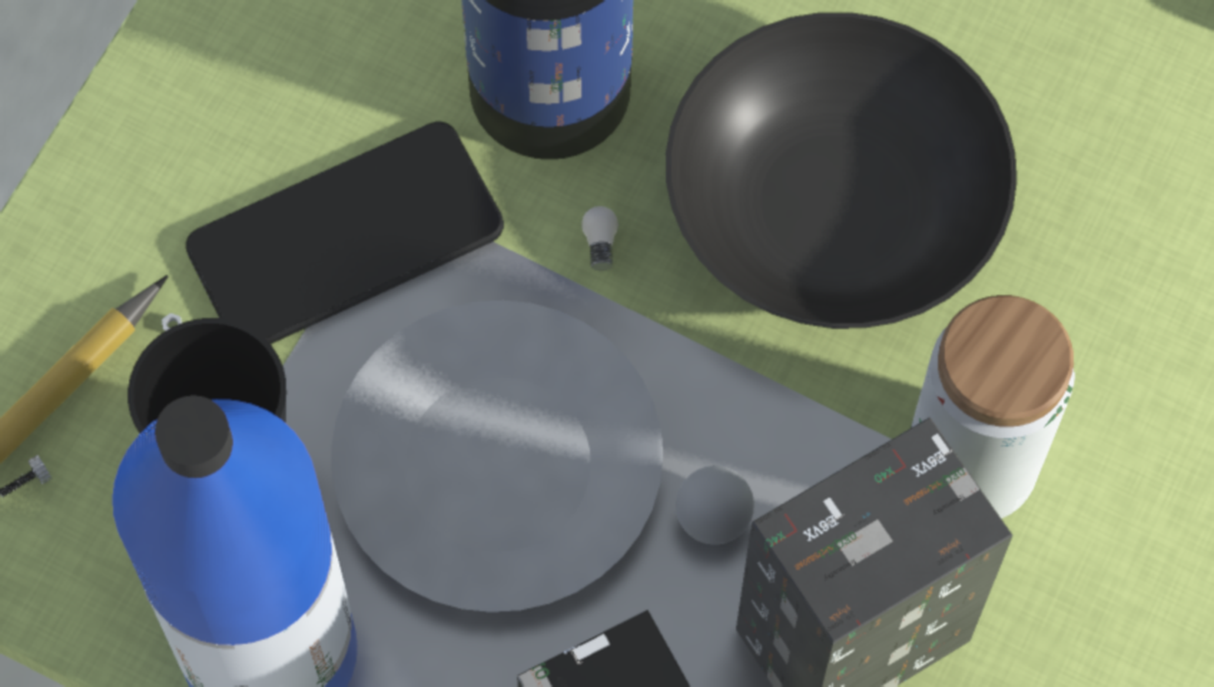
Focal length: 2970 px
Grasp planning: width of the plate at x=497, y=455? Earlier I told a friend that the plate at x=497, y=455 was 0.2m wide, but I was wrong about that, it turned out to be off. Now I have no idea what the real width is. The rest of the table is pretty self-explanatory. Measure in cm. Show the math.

Depth ≈ 151.0 cm
Opposite edges: (331, 456), (662, 456)
Apparent size = 662 − 331 = 331 px
Real size = depth × apparent size / focal length = 151.0 × 331 / 2970 = 16.8 cm
